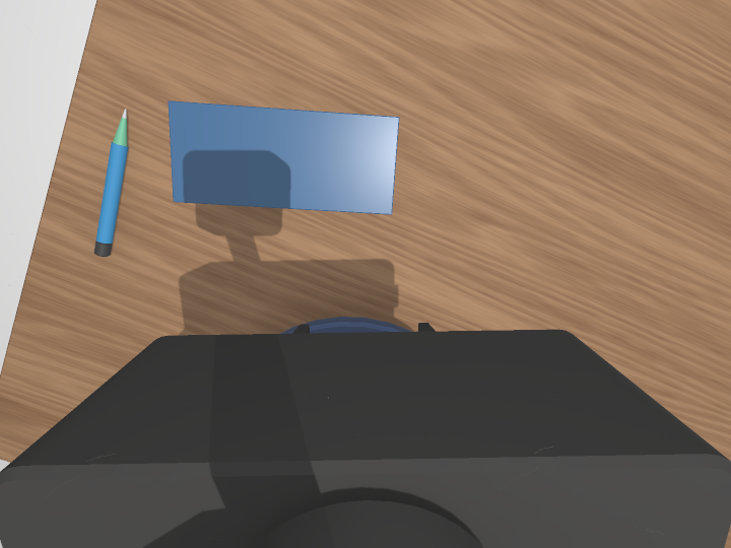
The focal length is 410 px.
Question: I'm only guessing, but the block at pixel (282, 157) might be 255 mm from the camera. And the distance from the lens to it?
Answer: Approx. 224 mm

